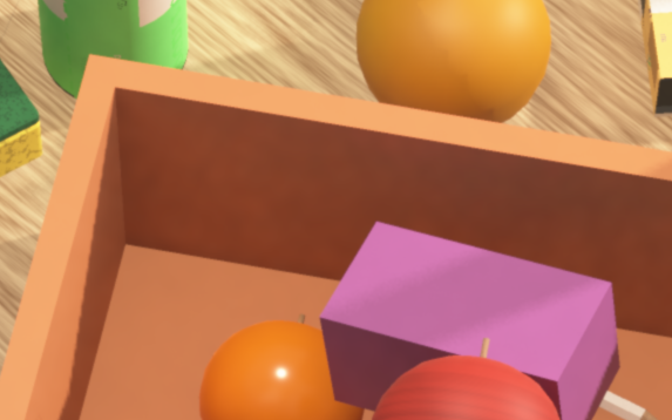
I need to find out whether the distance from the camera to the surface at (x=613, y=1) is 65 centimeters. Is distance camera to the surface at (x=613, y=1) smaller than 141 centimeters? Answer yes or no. No
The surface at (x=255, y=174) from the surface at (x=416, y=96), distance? Approx. 9 centimeters
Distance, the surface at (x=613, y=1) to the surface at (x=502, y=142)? Approx. 20 centimeters
